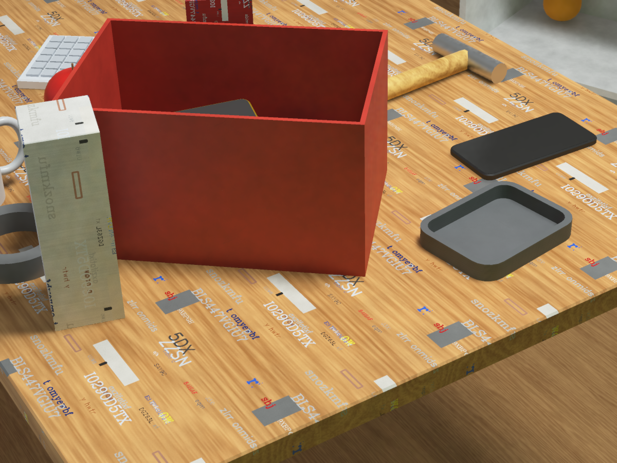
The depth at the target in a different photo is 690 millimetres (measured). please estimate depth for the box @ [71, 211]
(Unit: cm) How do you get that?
Real size ≈ 6.6 cm
Edge pixels: (34, 219), (109, 205)
Size in pixels = √((109 − 34)² + (219 − 205)²) = 76 px
Focal length ≈ 1280 px
Distance from the camera = focal length × real size ÷ size in pixels = 1280 × 6.6 ÷ 76 = 111.2 cm
